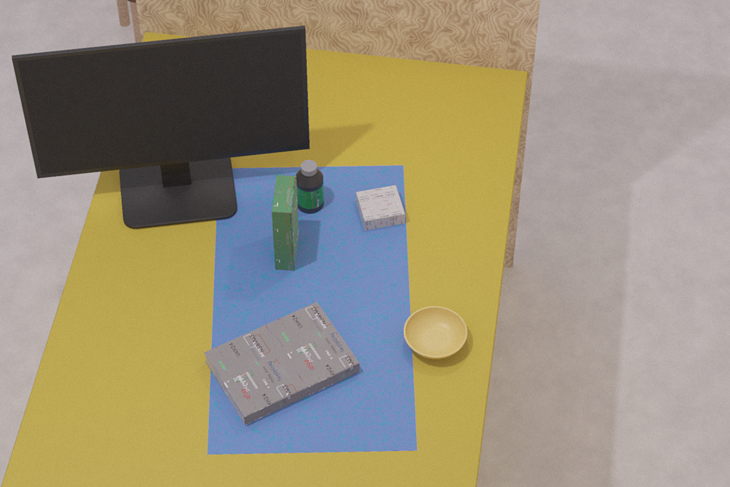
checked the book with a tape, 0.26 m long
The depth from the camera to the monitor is 3.7 m.
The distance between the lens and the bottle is 3.78 m.
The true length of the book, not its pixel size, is 0.26 m.
